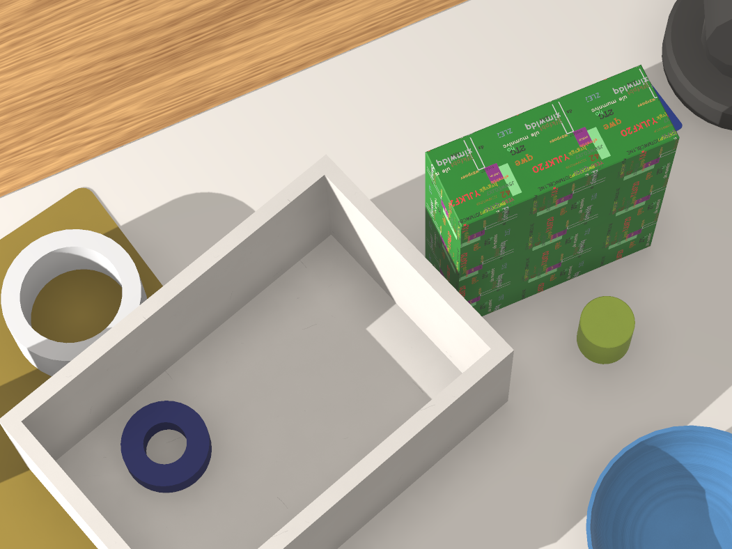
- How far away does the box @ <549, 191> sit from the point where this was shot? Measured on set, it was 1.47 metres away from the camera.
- 1.47 metres
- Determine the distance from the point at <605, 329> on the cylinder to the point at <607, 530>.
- 0.15 metres
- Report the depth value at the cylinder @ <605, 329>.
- 1.61 metres
